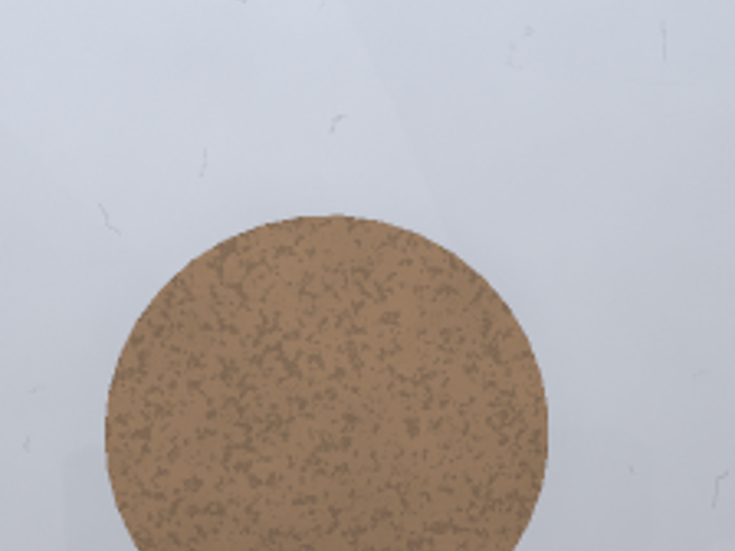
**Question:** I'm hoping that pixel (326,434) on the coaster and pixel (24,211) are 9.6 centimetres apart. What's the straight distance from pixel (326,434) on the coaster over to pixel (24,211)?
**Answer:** Approx. 8.4 centimetres.

